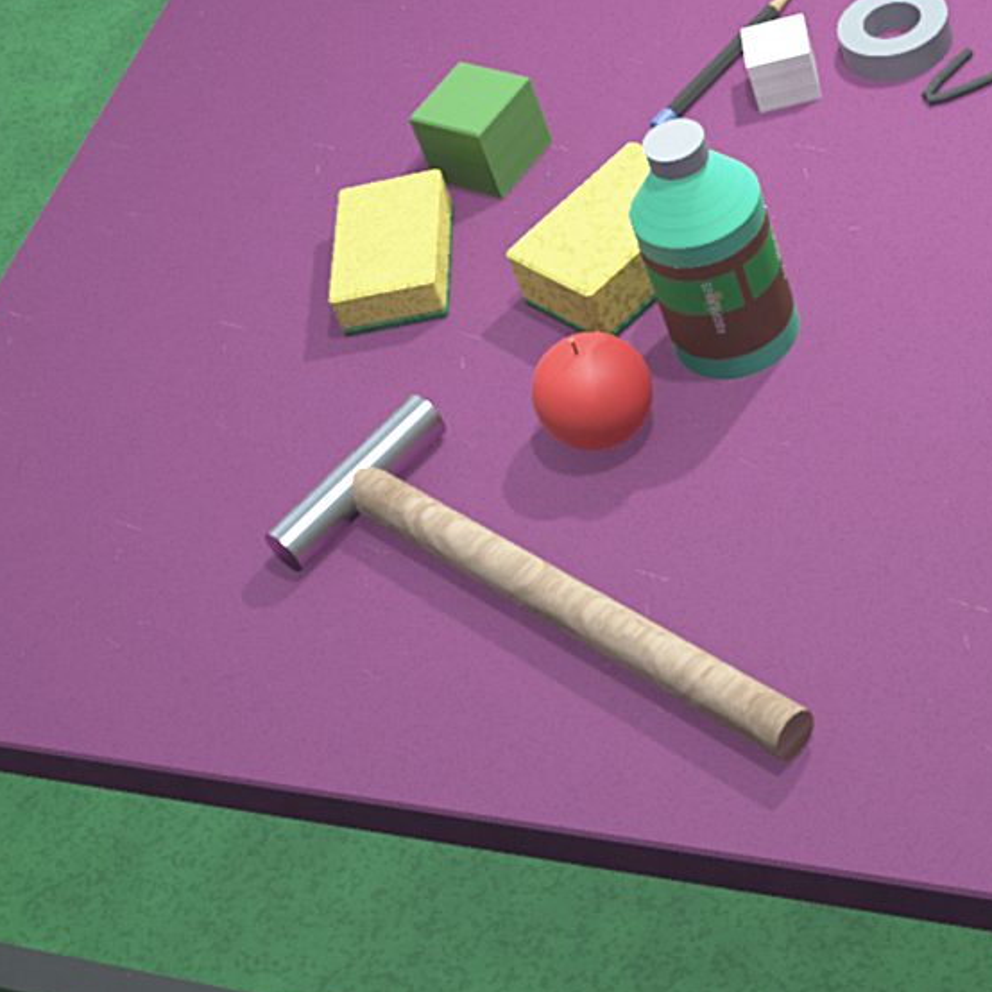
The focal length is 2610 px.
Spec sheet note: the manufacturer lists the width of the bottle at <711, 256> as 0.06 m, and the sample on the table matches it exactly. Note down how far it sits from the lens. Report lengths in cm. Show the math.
Real span = 6.0 cm (from the question)
Edges: (647, 269), (771, 227)
Span in the image = √((771 − 647)² + (269 − 227)²) = 131 px
Depth = focal length × real span / span in the image = 2610 × 6.0 / 131 = 119.5 cm
